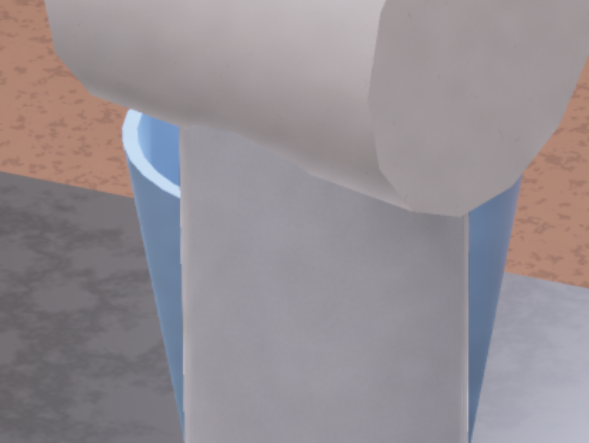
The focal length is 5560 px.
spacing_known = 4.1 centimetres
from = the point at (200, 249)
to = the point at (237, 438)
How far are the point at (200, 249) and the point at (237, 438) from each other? 4.1 centimetres
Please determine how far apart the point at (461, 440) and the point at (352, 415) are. about 3.8 centimetres
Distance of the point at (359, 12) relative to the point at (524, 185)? about 252.3 centimetres
